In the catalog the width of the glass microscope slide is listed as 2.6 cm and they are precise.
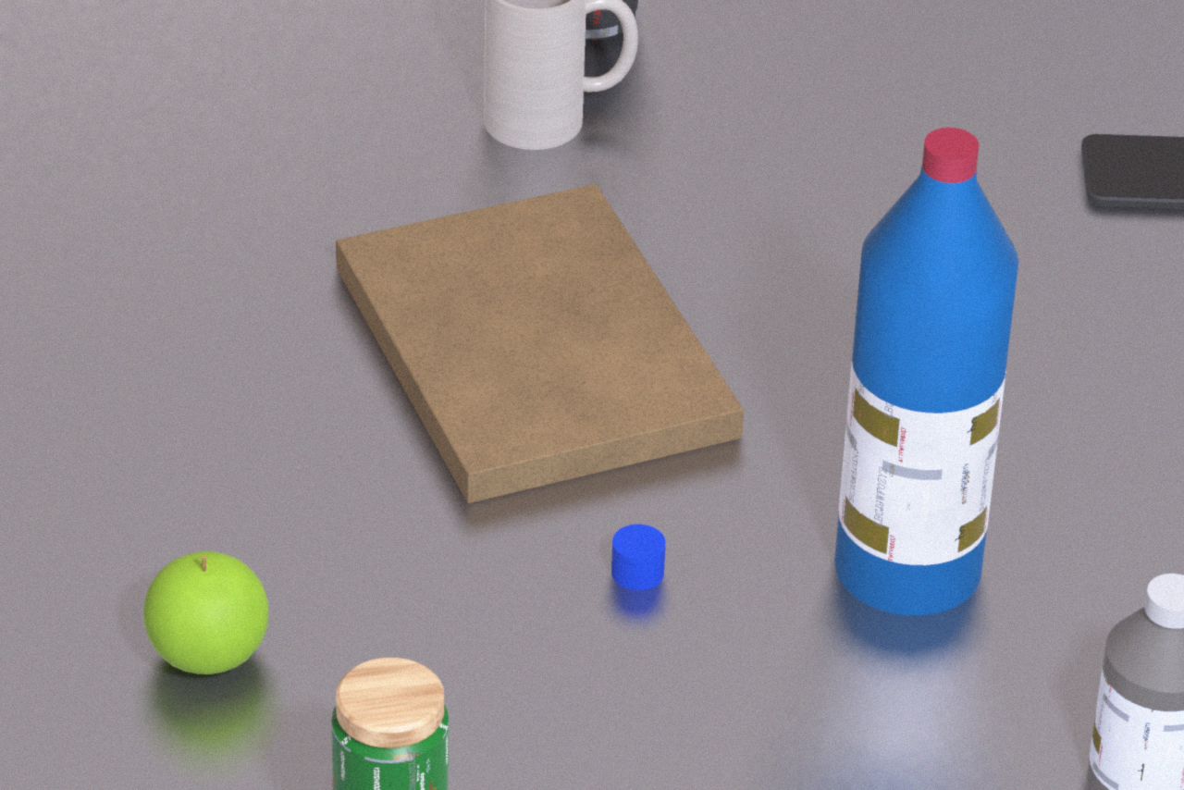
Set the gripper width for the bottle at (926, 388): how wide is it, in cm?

9 cm.

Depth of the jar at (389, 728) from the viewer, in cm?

215 cm.

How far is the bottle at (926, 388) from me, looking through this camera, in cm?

229 cm.

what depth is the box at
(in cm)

255 cm.

